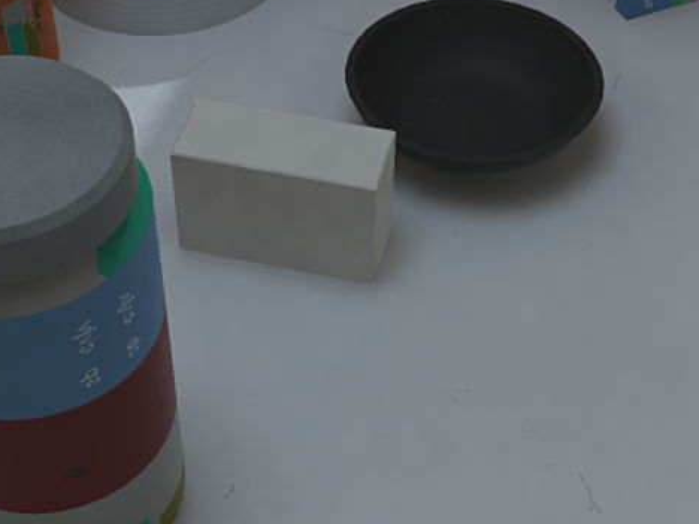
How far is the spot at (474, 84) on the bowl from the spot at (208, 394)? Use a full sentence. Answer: The spot at (474, 84) on the bowl and the spot at (208, 394) are 15.1cm apart.
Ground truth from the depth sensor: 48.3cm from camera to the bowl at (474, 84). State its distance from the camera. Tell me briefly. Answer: The depth at the bowl at (474, 84) is 48.3cm.
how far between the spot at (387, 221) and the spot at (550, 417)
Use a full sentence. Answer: A straight line from the spot at (387, 221) to the spot at (550, 417) would be 7.8cm long.
